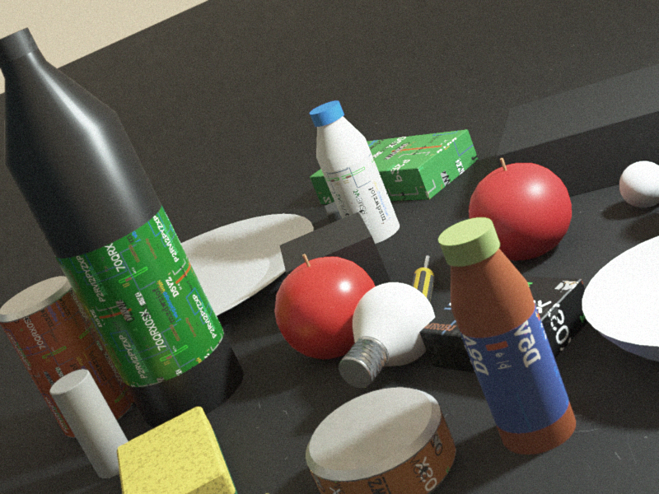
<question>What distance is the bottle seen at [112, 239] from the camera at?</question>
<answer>About 66.6 cm.</answer>
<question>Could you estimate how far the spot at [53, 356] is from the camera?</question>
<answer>About 73.2 cm.</answer>
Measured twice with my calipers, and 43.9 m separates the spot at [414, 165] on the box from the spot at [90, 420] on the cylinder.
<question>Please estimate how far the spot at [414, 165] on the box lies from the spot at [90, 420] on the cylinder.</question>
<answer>That 43.9 m doesn't fit this picture. I'd estimate 43.9 cm.</answer>
